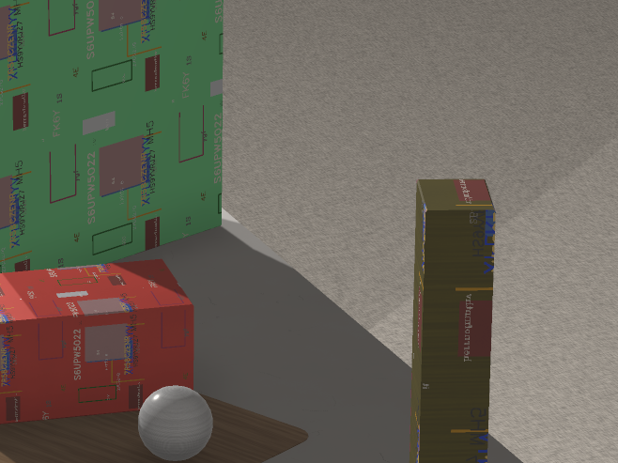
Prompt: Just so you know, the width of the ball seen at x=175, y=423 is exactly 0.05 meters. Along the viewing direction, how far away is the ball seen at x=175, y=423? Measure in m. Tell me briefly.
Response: The camera is 2.51 meters from the ball seen at x=175, y=423.

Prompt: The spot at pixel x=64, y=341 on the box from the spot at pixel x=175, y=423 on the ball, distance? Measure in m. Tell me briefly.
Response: It comes to 0.12 meters.

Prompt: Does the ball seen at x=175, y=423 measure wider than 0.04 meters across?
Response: Yes

